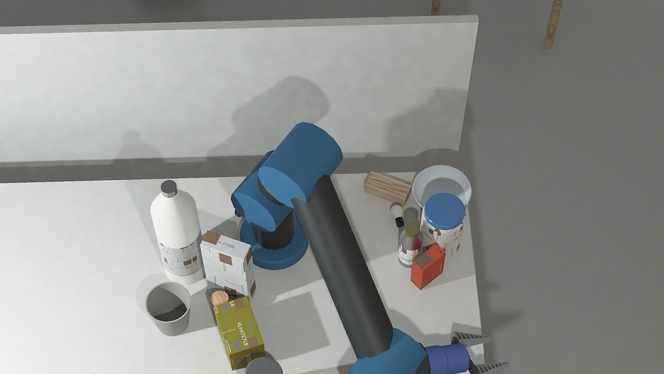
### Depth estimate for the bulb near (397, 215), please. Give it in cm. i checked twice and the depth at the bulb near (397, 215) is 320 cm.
It's 320 cm away.

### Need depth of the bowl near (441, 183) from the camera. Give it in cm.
328 cm.

